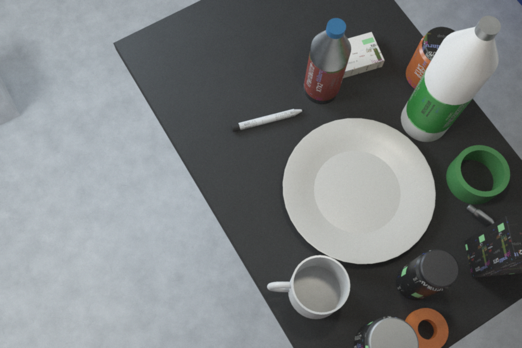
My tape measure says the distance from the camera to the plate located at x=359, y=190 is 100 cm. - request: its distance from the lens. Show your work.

Distance = 100.0 cm, as given
There's nothing to calculate: the depth is 100.0 cm.
